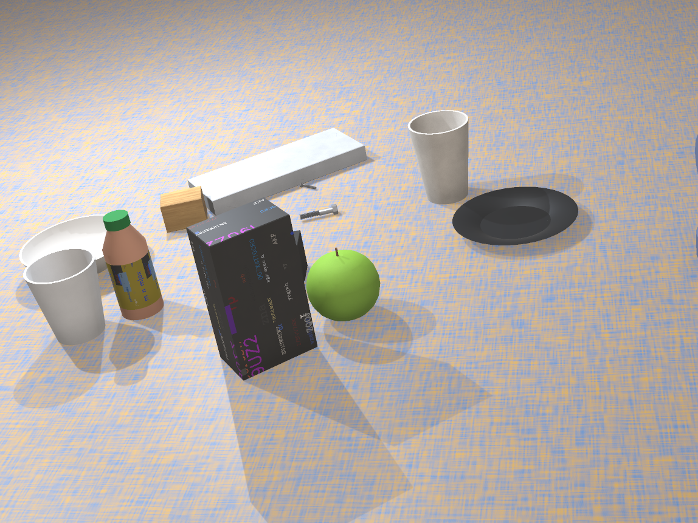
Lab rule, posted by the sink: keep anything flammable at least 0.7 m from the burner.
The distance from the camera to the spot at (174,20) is 2.5 m.
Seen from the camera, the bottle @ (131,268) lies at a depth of 1.3 m.
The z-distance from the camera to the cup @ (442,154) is 1.4 m.
